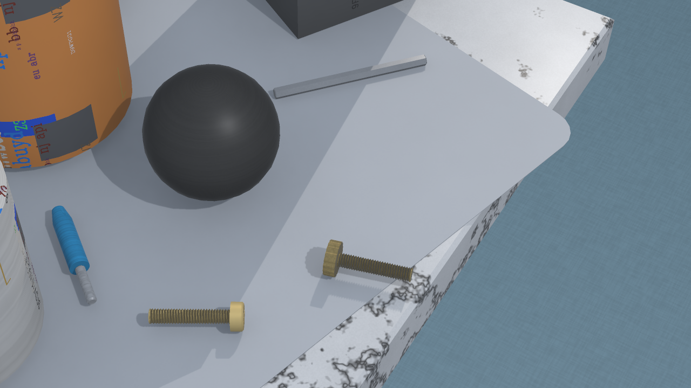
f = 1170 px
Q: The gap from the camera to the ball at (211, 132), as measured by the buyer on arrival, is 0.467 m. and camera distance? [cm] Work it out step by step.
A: Depth = 46.7 cm (given)
Answer: 46.7 cm
